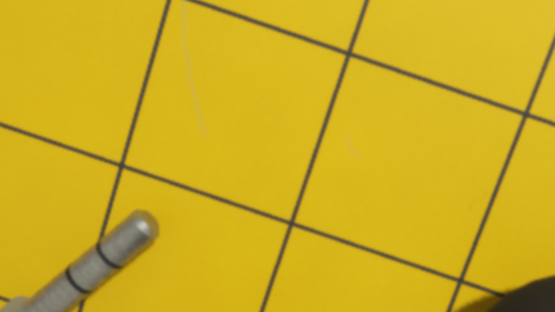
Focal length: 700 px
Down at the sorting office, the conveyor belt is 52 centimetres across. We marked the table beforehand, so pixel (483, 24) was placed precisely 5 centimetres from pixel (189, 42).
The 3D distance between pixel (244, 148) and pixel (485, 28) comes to 5 centimetres.
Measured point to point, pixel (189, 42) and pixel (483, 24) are 5 centimetres apart.
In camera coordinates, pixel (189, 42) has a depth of 12 centimetres.
